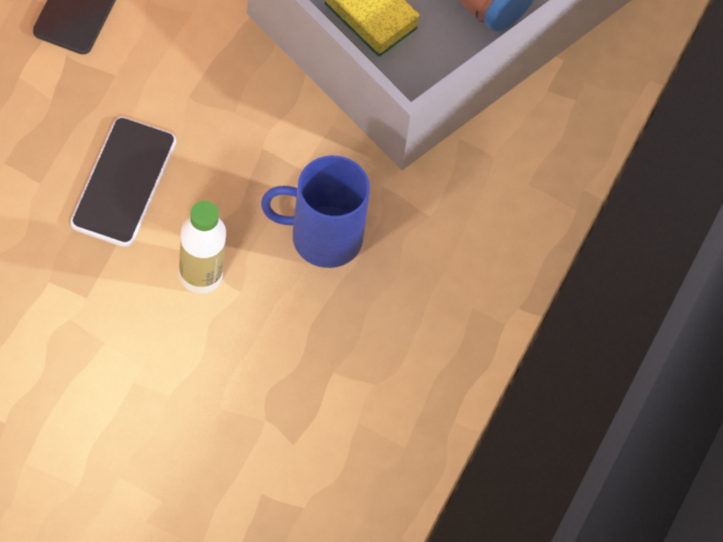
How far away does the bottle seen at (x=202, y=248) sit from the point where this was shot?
14.2 ft
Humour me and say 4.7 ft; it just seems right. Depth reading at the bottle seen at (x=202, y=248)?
14.2 ft
